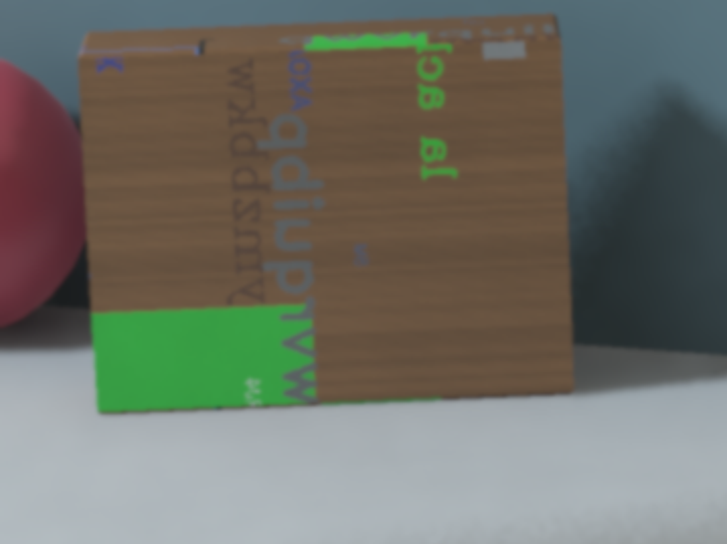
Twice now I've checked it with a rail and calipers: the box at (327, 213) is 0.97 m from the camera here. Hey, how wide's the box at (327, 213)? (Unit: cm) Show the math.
Distance from the camera: about 97.0 cm (as stated)
Edge pixels: (88, 223), (565, 204)
Span in pixels = sqrt((565 - 88)^2 + (223 - 204)^2) = 477 px
Focal length: about 5310 px
Real span = distance from the camera * span in pixels / focal length = 97.0 * 477 / 5310 = 8.7 cm
